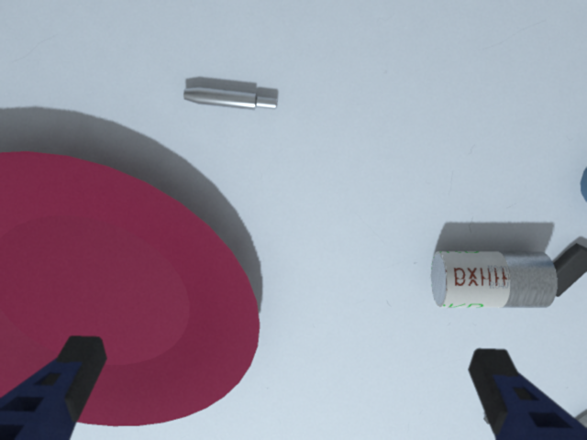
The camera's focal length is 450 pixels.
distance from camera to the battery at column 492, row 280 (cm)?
25.1
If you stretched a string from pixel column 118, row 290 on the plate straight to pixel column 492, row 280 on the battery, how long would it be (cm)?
23
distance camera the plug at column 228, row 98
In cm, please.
22.1
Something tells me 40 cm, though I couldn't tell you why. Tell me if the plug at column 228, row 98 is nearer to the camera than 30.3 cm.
Yes
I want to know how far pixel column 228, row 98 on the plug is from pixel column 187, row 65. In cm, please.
2.6
